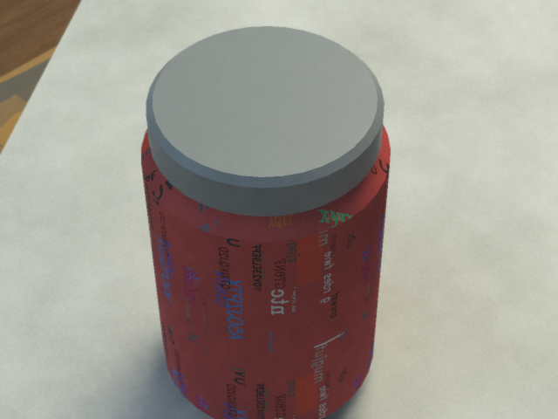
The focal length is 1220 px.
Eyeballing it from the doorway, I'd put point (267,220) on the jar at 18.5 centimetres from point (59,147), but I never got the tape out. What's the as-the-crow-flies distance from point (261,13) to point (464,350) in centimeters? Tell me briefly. Estimated: 20.3 cm.
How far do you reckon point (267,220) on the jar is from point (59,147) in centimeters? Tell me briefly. Somewhere around 19 cm.
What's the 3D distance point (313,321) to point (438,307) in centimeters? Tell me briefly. Approximately 9.3 cm.
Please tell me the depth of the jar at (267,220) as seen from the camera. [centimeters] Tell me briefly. 33.1 cm.
